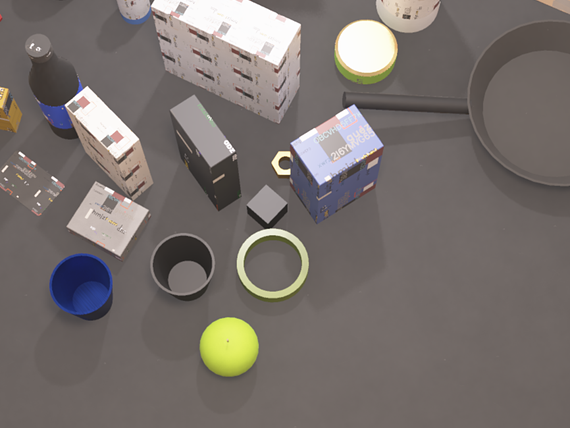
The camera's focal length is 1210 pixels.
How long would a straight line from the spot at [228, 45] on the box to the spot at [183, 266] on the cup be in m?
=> ~0.3 m
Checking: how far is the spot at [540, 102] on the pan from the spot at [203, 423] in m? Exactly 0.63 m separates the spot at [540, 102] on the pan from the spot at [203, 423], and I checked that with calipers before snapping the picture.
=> 0.63 m
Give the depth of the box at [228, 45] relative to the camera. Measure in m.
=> ~1.49 m
